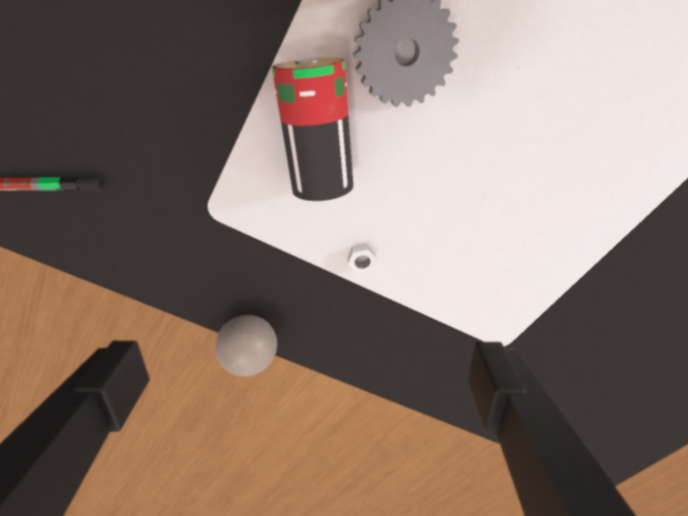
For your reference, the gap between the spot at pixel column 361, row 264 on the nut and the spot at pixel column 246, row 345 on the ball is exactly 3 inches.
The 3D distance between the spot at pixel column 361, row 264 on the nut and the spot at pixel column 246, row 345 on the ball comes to 3 inches.
